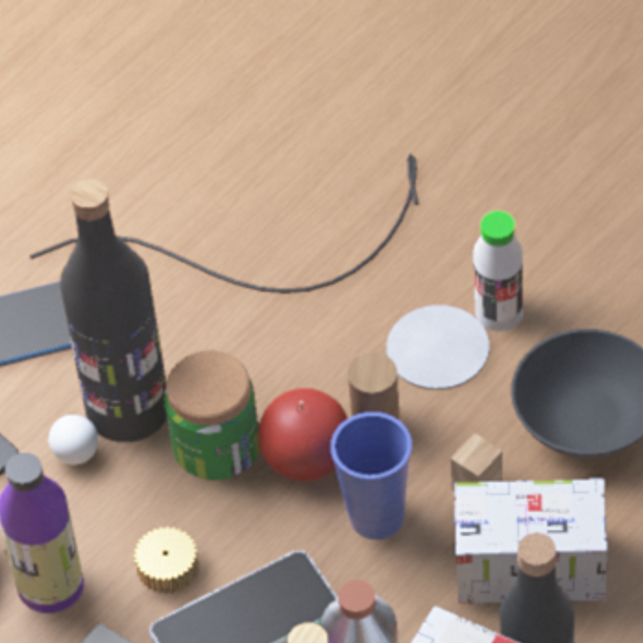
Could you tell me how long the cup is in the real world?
0.11 m
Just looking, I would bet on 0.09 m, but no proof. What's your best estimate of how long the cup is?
0.11 m
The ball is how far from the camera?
2.94 m
